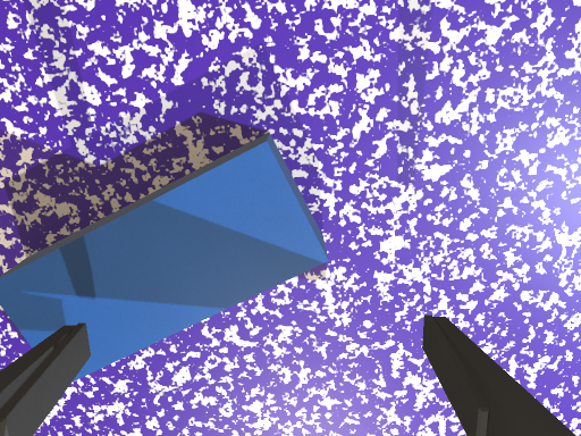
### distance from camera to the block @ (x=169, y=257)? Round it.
13cm

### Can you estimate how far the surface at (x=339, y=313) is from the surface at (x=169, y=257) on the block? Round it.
6cm

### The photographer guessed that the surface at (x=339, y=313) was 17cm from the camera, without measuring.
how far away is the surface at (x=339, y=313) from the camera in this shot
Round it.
16cm

